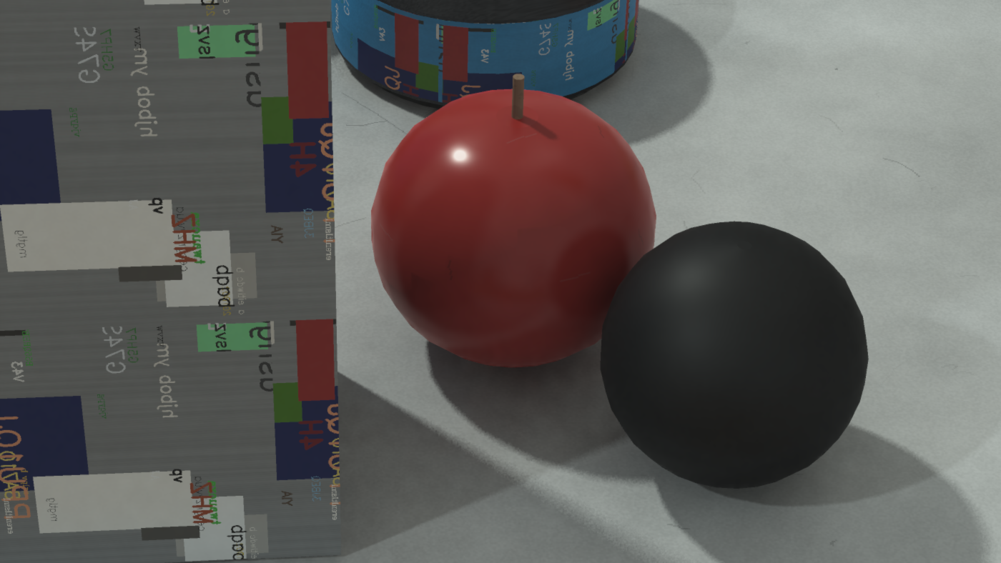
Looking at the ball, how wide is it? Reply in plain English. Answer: About 5.5 cm.
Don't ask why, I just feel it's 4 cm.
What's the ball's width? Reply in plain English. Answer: 5.5 cm, roughly.
